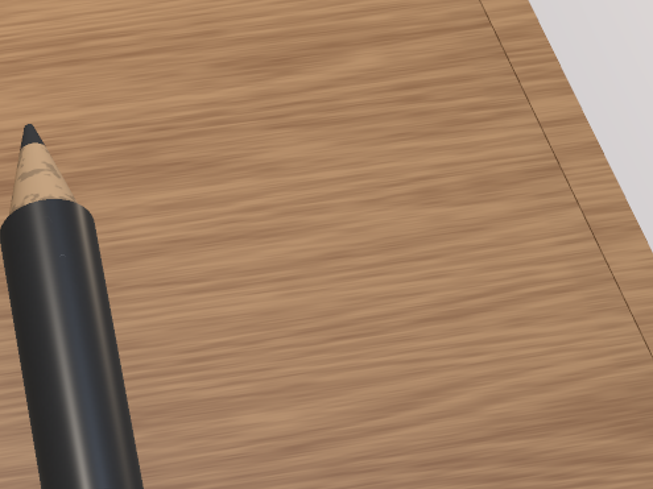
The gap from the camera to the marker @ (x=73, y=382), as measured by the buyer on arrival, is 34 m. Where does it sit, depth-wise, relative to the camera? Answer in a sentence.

About 0.798 m, going by the photo. Is 34 m a typo?

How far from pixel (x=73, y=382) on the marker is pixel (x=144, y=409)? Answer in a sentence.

It's about 0.025 m.

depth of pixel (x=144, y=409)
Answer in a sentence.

Pixel (x=144, y=409) sits about 0.819 m away.

